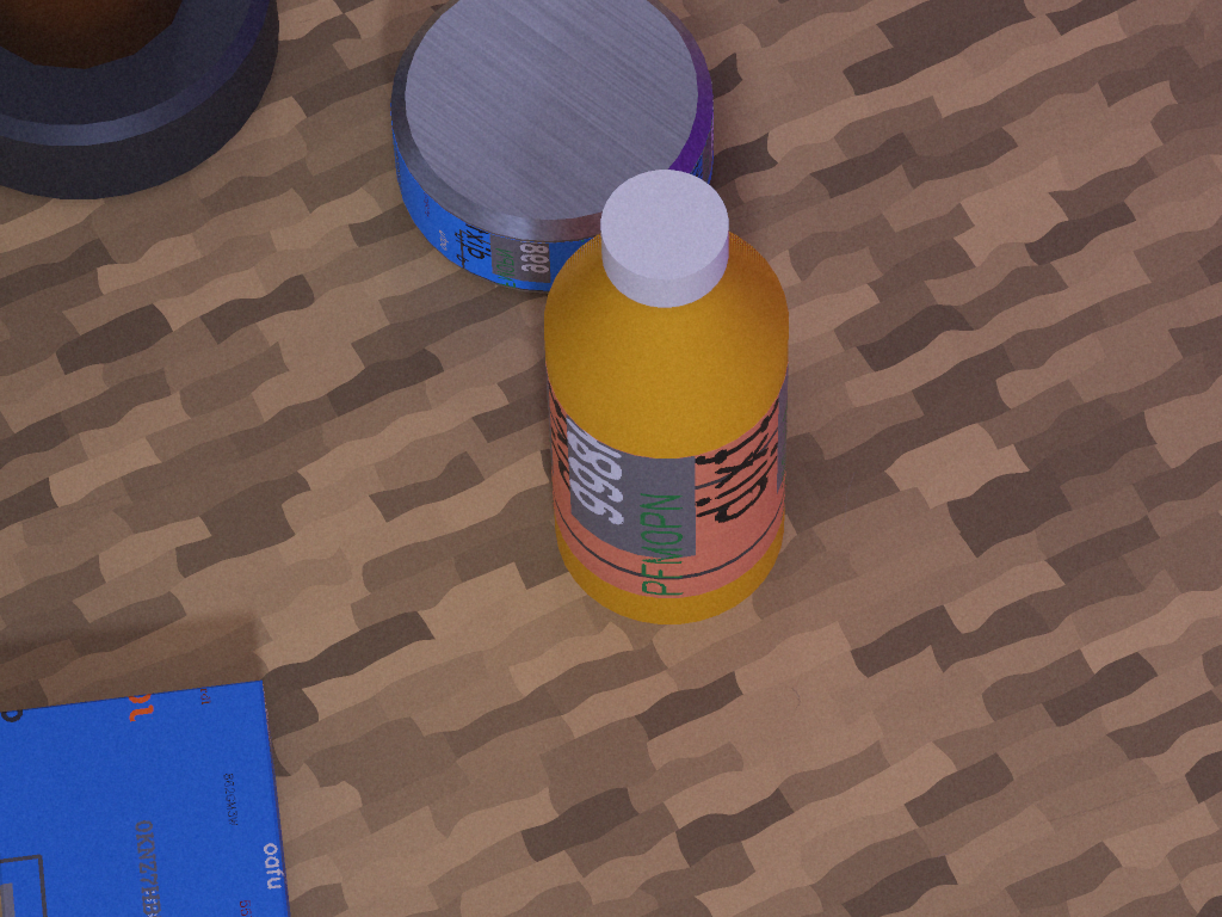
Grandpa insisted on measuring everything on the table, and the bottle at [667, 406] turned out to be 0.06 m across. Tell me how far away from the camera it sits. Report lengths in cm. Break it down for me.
Real span ≈ 6.0 cm, as given
Edge pixels: (548, 397), (787, 397)
Span in pixels = 787 − 548 = 239 px
Focal length ≈ 5400 px
Distance = focal length × real span / span in pixels = 5400 × 6.0 / 239 = 135.6 cm
